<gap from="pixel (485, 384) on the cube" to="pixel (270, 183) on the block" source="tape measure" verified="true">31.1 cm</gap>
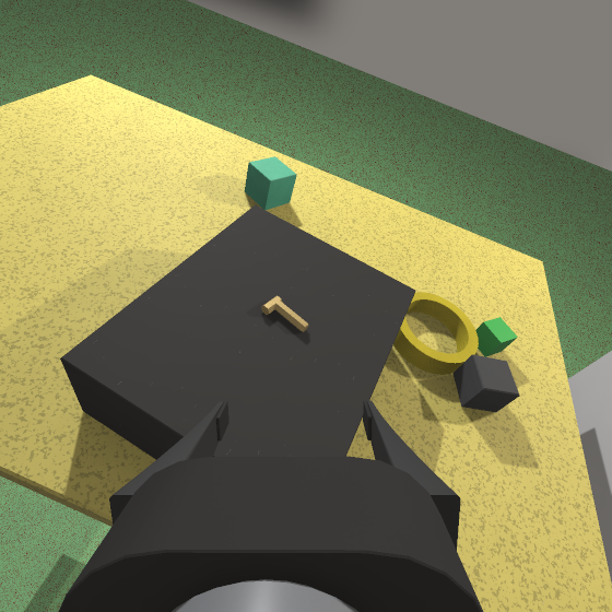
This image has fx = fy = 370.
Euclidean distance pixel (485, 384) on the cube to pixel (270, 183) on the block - 31.1 cm
